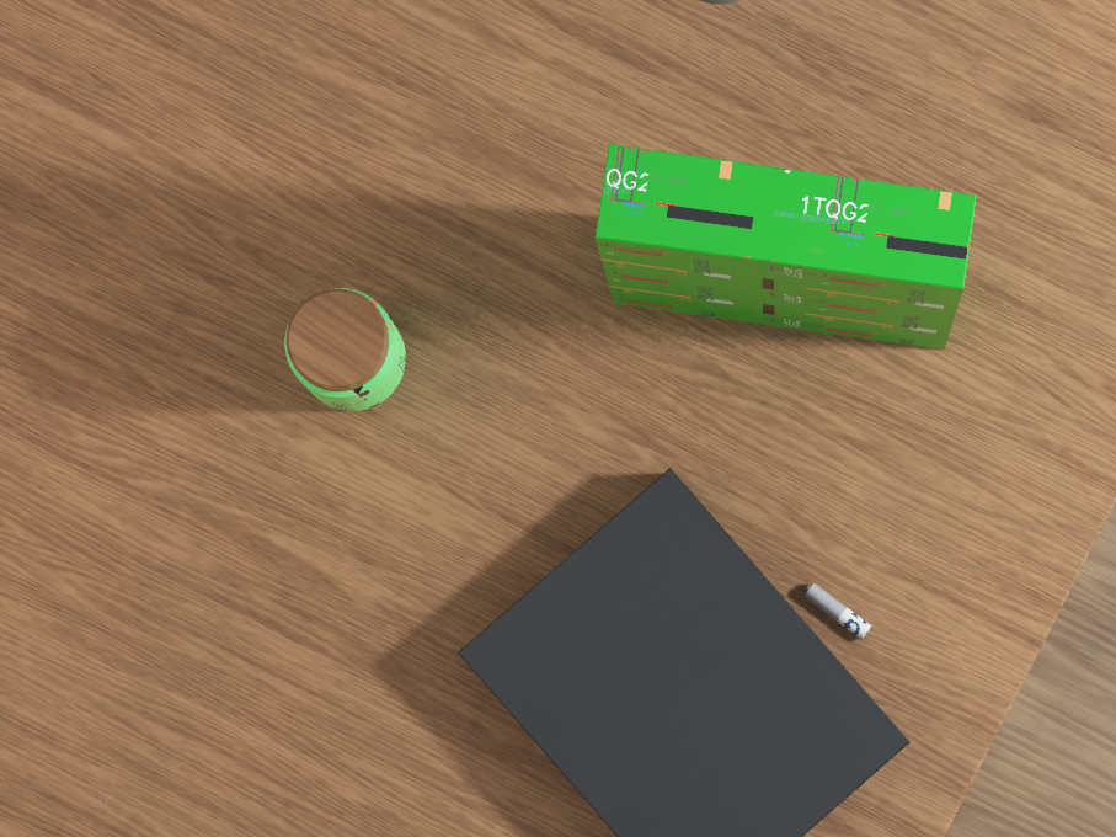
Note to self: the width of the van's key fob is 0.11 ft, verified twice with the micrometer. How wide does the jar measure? 0.2 ft
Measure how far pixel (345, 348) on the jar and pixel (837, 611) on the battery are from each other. 1.1 ft
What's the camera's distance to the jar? 9.1 ft
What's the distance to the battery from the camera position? 9.4 ft
